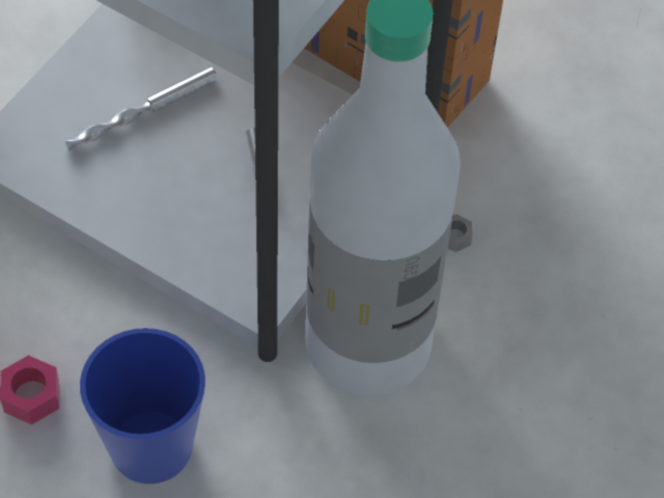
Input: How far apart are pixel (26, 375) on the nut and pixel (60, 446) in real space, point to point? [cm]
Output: Between pixel (26, 375) on the nut and pixel (60, 446), the distance is 4.8 cm.
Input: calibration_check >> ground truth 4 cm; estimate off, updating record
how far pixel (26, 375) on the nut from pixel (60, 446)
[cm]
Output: A string stretched from pixel (26, 375) on the nut to pixel (60, 446) would measure 4 cm.
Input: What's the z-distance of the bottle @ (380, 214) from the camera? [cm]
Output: The camera sees the bottle @ (380, 214) at a depth of 71.4 cm.
